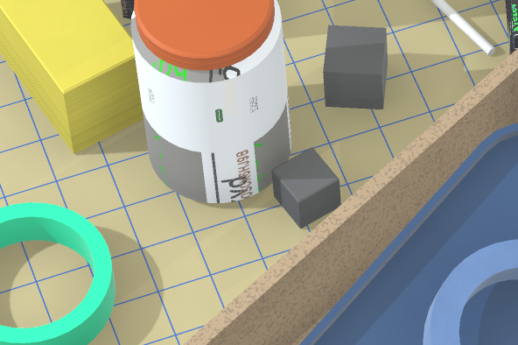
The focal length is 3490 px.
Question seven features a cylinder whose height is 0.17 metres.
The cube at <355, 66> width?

approximately 0.04 metres

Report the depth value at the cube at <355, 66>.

approximately 2.04 metres

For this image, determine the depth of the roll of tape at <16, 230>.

approximately 2.01 metres

